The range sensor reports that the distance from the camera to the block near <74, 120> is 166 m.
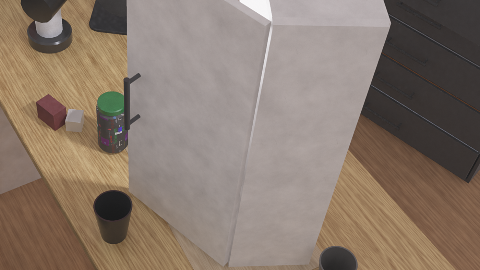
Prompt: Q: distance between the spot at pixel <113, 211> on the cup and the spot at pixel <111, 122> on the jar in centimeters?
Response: Around 19 cm

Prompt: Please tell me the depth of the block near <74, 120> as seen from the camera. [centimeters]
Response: Roughly 166 cm. The 166 m figure must have the wrong number or unit.

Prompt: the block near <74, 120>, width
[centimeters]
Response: Around 4 cm

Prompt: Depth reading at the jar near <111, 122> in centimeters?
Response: Around 157 cm

